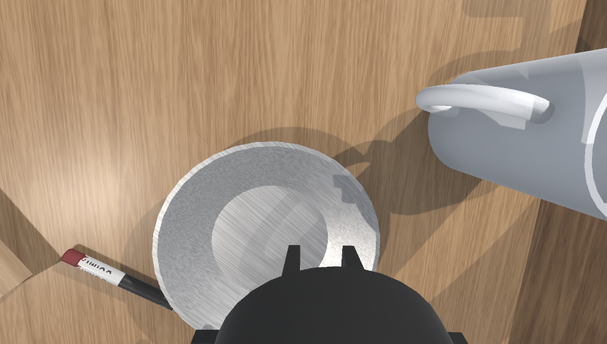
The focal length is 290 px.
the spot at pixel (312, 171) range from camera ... 19.4 cm
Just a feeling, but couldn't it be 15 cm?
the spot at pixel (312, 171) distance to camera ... 19.4 cm
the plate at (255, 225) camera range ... 20.9 cm
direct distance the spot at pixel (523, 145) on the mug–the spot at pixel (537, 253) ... 57 cm
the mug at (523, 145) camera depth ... 13.4 cm
